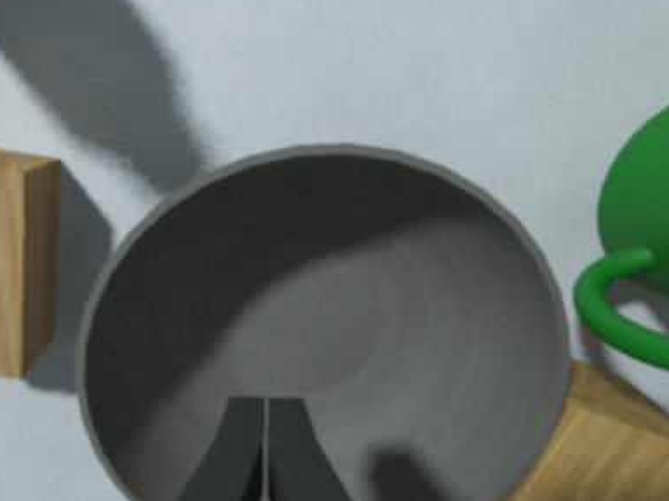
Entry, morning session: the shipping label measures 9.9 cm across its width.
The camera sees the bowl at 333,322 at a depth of 23.1 cm.
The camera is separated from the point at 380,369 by 23.9 cm.
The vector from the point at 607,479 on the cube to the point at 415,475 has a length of 6.7 cm.
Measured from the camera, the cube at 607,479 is 20 cm away.
